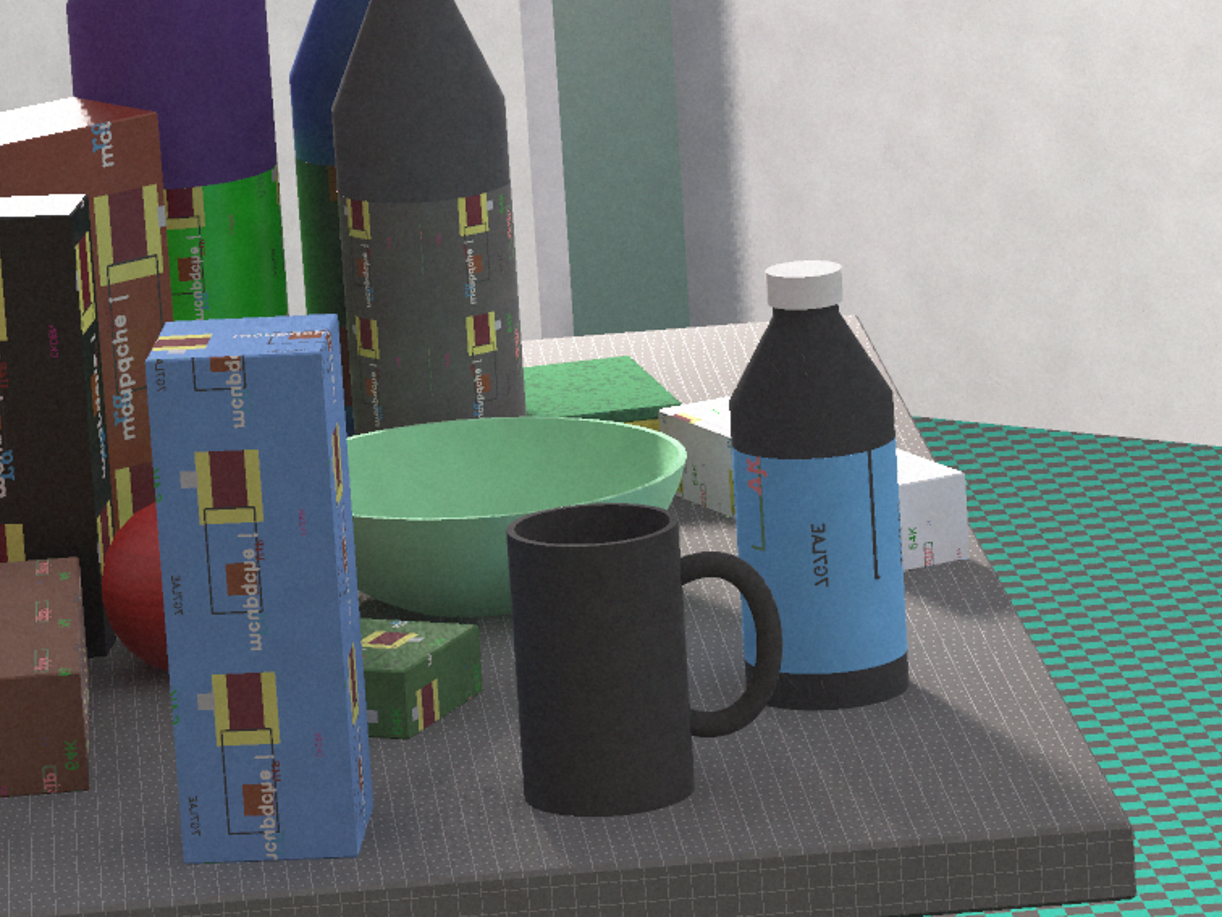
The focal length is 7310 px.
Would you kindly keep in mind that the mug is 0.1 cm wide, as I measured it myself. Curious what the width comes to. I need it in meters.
It looks closer to 0.1 m, so I'd double-check that 0.1 cm.
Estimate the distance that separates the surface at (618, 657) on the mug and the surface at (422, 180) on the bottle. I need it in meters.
0.46 m
